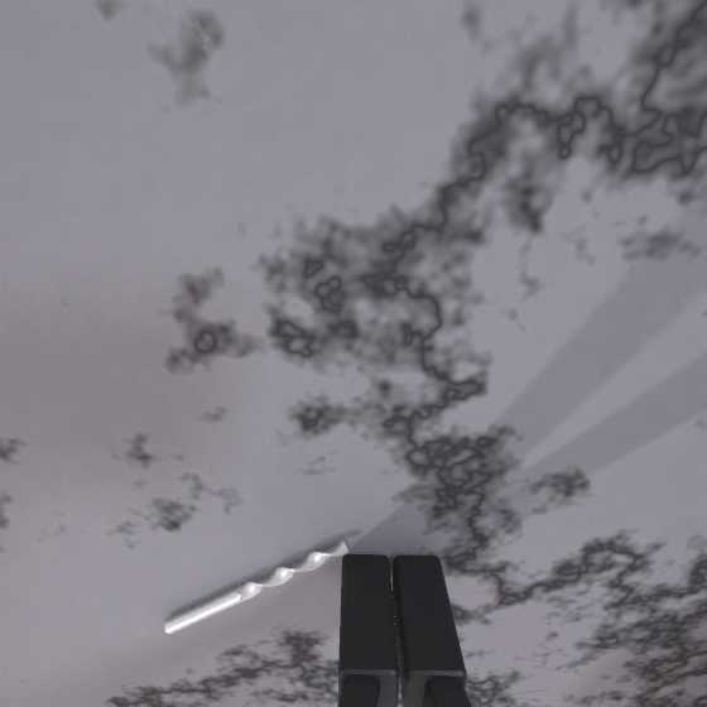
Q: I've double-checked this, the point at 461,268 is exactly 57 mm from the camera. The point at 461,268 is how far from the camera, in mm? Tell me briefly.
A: The point at 461,268 is at a depth of 57 mm.
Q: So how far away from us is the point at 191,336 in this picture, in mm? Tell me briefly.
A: Measured from the camera, the point at 191,336 is 61 mm away.
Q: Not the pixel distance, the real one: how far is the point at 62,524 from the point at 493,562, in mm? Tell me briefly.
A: Straight-line distance, the point at 62,524 to the point at 493,562: 76 mm.
